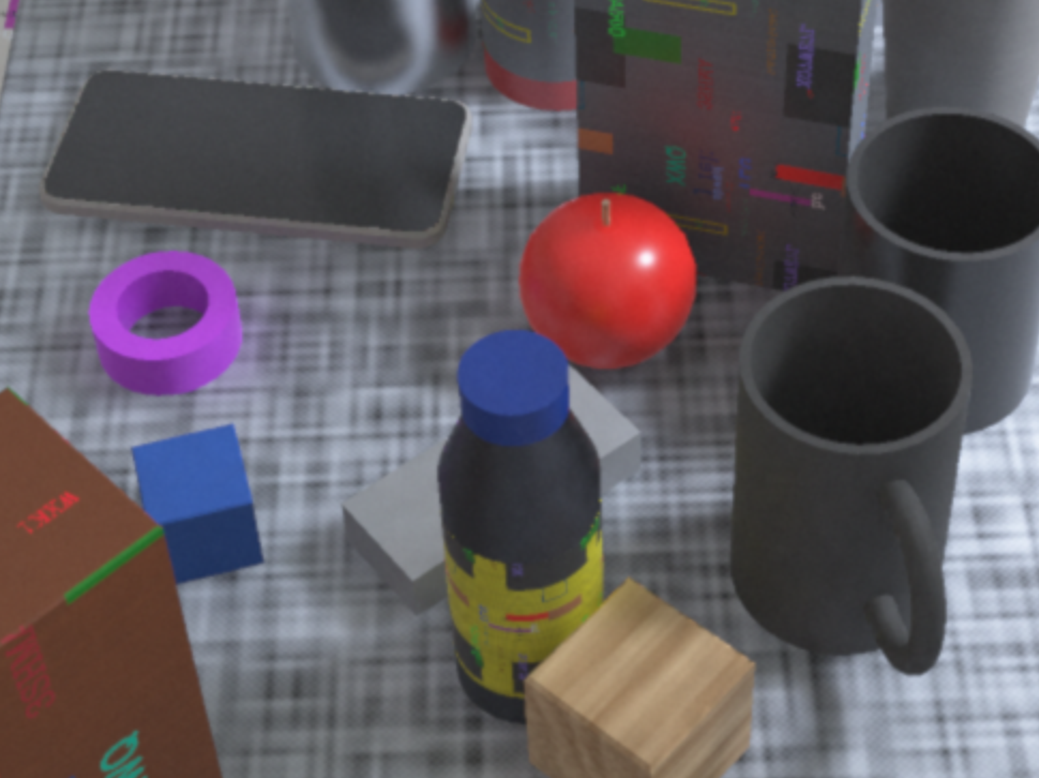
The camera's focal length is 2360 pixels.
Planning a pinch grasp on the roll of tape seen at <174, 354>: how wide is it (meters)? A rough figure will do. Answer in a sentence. Measured across, the roll of tape seen at <174, 354> comes to 0.05 metres.
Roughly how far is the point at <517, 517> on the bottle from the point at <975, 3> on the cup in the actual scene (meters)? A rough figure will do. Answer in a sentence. Measured point to point, the point at <517, 517> on the bottle and the point at <975, 3> on the cup are 0.27 metres apart.
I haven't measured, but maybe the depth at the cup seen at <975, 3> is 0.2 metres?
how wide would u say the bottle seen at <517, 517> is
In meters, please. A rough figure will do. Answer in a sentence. The span of the bottle seen at <517, 517> from edge to edge is 0.04 metres.
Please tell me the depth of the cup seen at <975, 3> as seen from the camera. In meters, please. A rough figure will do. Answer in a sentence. Along the camera's viewing axis, the cup seen at <975, 3> is 0.8 metres out.
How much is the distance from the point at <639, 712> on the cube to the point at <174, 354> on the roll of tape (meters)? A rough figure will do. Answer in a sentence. The Euclidean distance from the point at <639, 712> on the cube to the point at <174, 354> on the roll of tape measures 0.22 metres.
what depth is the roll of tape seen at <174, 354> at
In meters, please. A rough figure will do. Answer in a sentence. The distance from the camera to the roll of tape seen at <174, 354> is 0.8 metres.
